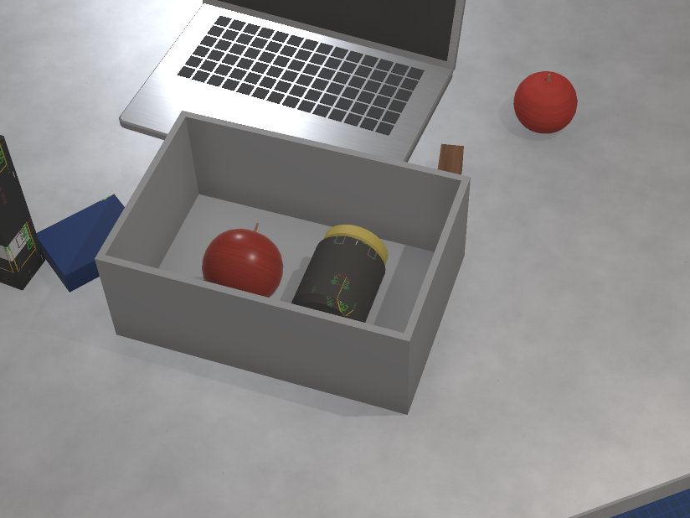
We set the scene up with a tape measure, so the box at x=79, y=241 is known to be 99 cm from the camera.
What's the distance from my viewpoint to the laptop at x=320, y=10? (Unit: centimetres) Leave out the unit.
114
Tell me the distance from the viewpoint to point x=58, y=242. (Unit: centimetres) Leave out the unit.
99
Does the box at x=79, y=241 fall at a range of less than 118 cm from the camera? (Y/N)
Y.
